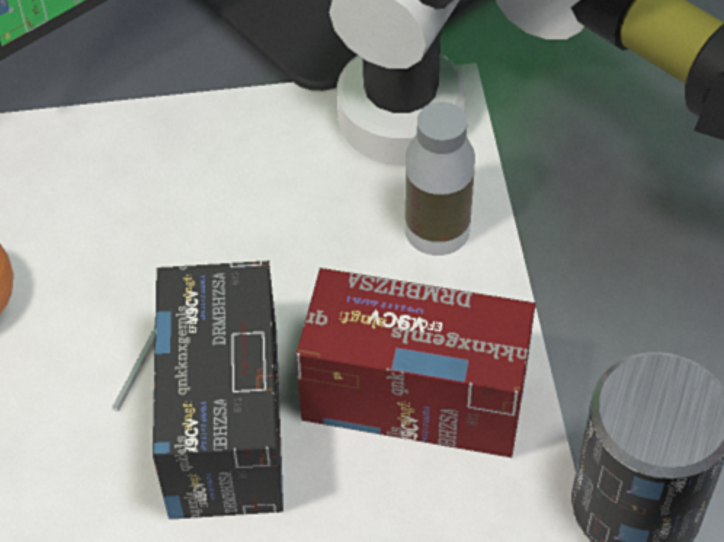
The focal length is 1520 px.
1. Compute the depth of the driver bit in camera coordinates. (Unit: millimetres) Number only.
921
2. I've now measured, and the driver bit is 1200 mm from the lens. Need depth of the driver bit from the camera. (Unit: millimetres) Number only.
1200
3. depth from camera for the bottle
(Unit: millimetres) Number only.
1193
